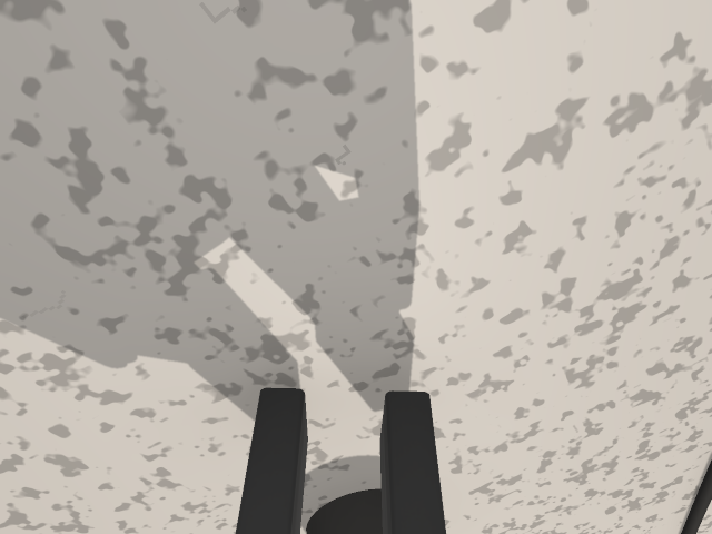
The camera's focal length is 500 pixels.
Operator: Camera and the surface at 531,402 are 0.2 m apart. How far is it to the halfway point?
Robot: 0.1 m.
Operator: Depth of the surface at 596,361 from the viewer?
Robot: 0.191 m.
